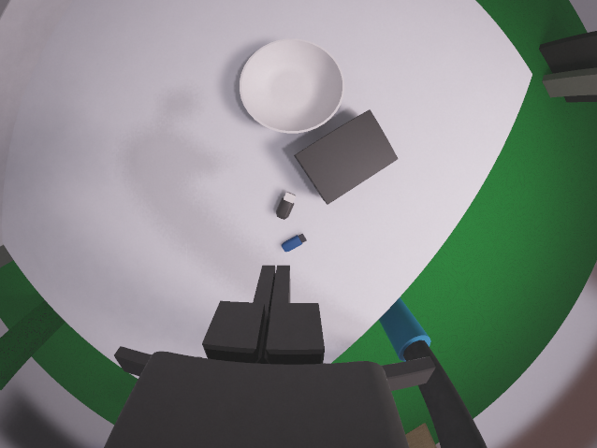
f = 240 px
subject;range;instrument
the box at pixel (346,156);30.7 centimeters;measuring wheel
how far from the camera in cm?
30.7 centimeters
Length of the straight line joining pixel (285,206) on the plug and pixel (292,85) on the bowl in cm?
19 centimeters
